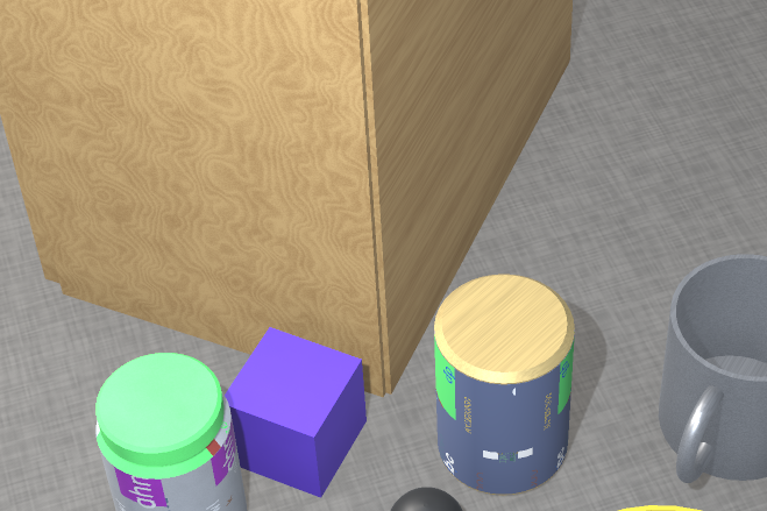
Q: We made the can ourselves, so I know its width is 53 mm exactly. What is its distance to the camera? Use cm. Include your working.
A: Physical size = 5.3 cm (given)
Opposite edges: (435, 384), (570, 384)
Size in the image = 570 - 435 = 135 px
Focal length ≈ 1820 px
Distance = focal length × physical size / size in the image = 1820 × 5.3 / 135 = 71.5 cm
